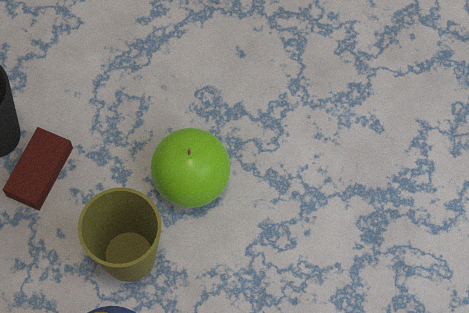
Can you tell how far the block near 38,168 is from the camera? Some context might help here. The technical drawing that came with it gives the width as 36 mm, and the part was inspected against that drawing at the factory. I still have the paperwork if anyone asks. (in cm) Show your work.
Physical size = 3.6 cm (given)
Edge pixels: (20, 158), (56, 178)
Size in the image = √((56 - 20)² + (178 - 158)²) = 41 px
Focal length ≈ 940 px
Distance from the camera = focal length · physical size / size in the image = 940 · 3.6 / 41 = 82.5 cm
